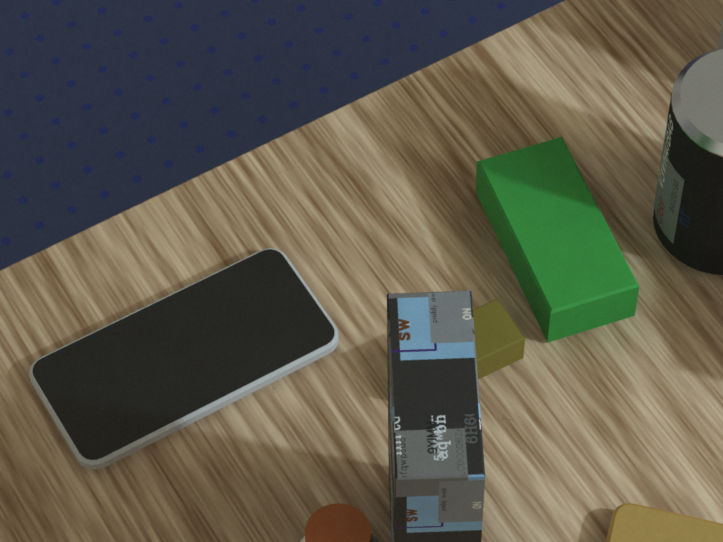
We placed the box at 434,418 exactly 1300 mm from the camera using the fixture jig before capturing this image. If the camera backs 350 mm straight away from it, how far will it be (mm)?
1650 mm.

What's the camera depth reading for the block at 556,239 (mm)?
1612 mm.

